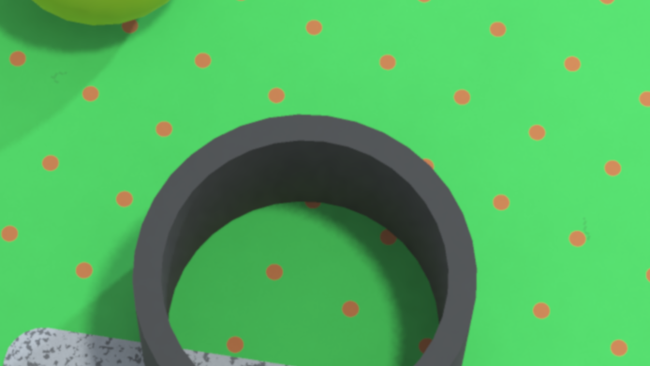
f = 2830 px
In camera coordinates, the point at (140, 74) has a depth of 82.1cm.
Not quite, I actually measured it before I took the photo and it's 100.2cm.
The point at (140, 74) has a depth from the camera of 100.2cm.
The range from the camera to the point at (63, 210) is 98.4cm.
